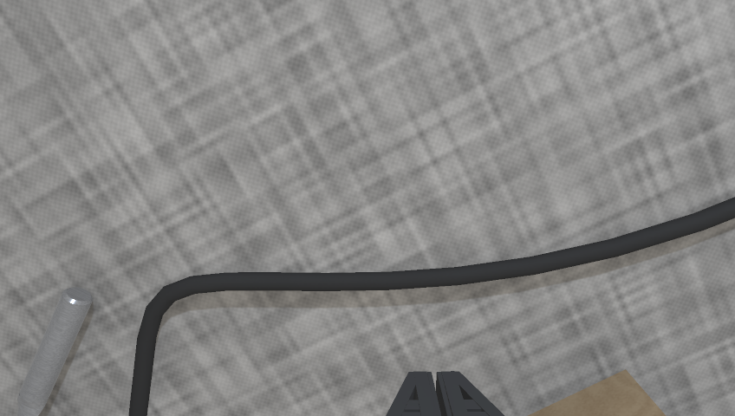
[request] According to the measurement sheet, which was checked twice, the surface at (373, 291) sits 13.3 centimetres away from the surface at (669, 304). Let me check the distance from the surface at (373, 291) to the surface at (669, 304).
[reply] 13.3 centimetres
